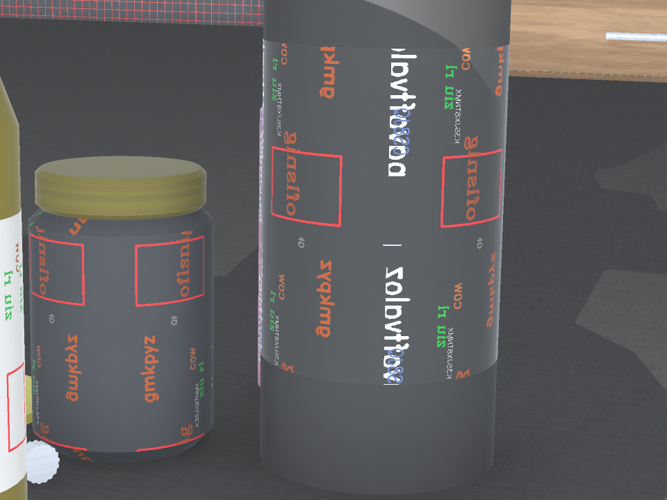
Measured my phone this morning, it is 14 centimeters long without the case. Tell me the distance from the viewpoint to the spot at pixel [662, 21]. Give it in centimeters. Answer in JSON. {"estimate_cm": 224.6}
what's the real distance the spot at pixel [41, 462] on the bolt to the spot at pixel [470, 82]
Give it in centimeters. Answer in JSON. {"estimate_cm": 20}
